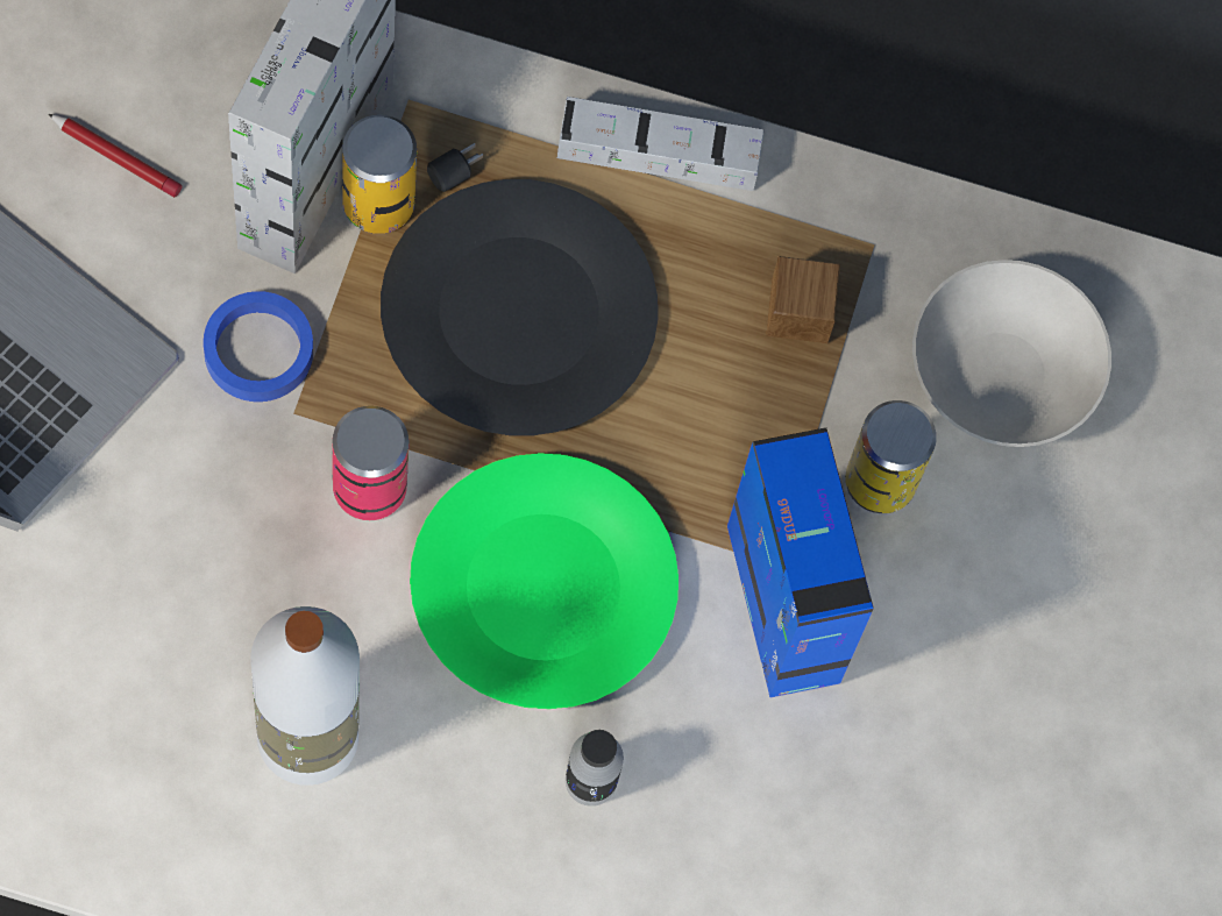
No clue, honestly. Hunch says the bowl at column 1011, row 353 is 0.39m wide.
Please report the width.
The bowl at column 1011, row 353: about 0.18m.

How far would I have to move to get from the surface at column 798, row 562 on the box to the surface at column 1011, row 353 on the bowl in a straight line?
Around 0.42m, point to point.

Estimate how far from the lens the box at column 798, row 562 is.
Its depth is about 3.02m.

